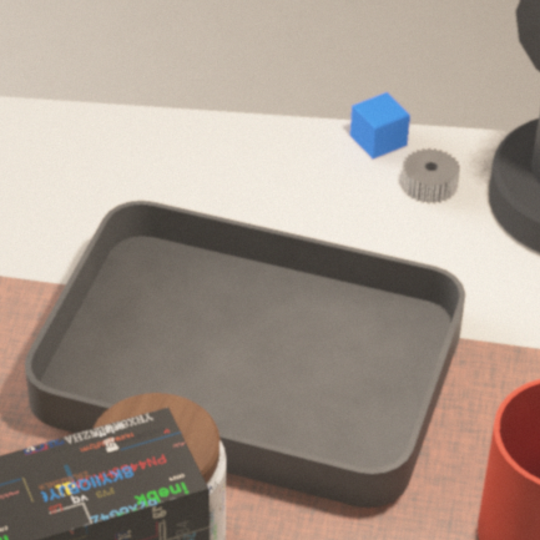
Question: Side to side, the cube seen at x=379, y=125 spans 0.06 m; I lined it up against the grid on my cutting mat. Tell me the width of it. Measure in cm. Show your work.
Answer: Actual size ≈ 6.0 cm (your figure)
So the width is 6.0 cm.
